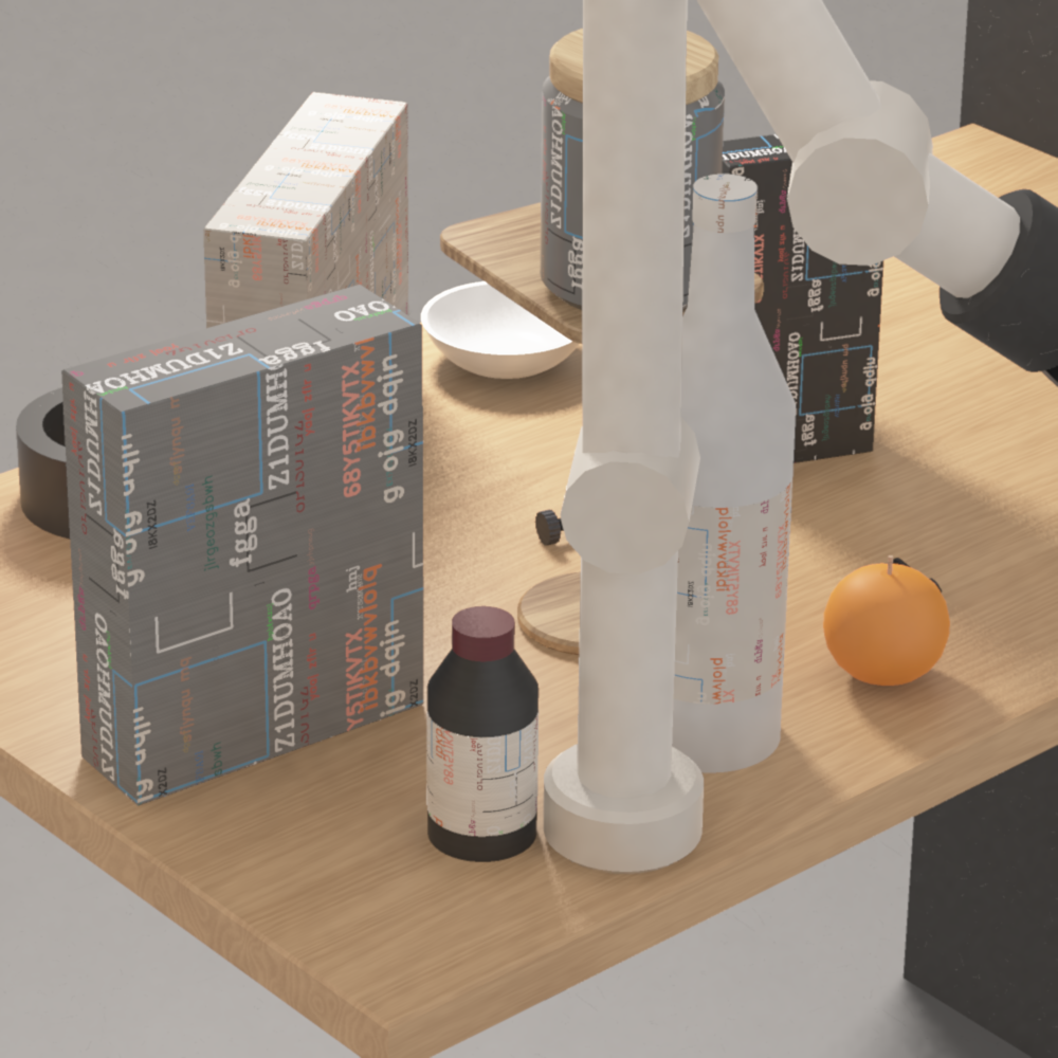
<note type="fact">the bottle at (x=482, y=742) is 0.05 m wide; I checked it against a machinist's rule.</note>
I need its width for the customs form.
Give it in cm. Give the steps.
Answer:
Actual span ≈ 5.0 cm (from the question)
So the width is 5.0 cm.
